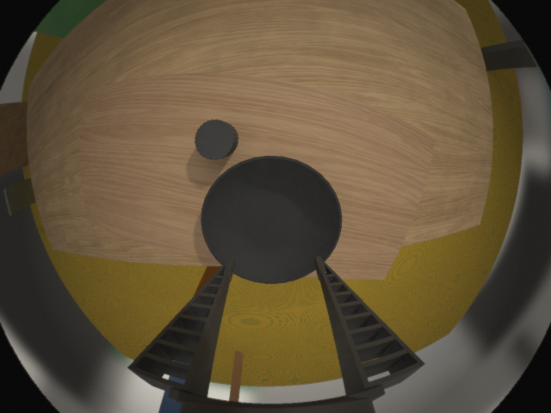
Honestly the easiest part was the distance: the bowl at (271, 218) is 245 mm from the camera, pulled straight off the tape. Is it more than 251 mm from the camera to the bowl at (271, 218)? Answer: nope
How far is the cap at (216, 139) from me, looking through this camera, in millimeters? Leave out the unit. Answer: 184
